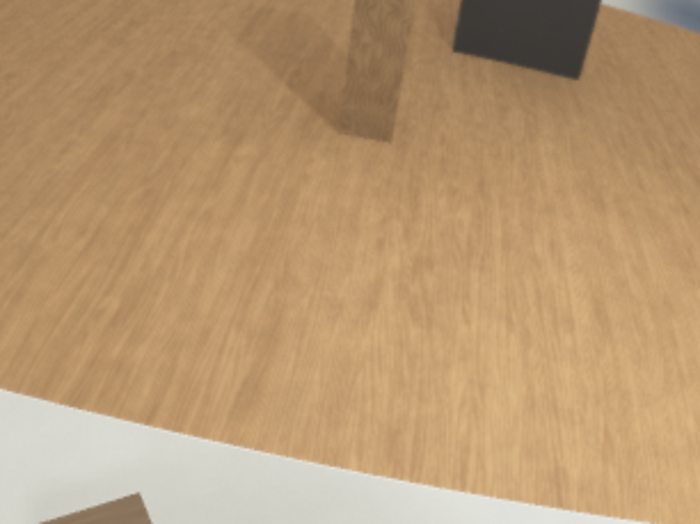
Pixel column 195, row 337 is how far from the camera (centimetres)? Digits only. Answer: 144
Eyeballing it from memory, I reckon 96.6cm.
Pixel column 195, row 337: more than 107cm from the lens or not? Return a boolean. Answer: true
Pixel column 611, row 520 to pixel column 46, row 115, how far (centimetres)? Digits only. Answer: 229
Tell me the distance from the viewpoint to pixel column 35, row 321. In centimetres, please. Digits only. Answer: 141.1
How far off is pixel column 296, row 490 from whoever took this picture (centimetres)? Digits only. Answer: 16.4
